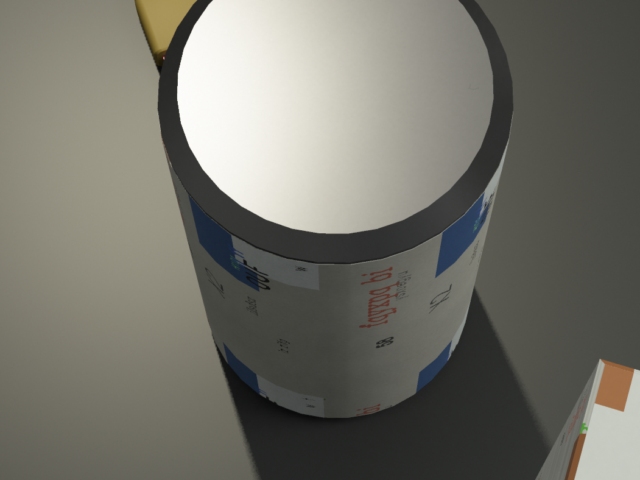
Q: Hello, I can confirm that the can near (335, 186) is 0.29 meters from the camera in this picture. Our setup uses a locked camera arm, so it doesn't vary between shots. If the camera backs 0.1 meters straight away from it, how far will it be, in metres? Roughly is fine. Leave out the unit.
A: 0.39
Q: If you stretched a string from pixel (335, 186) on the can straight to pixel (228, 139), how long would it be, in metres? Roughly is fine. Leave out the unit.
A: 0.02
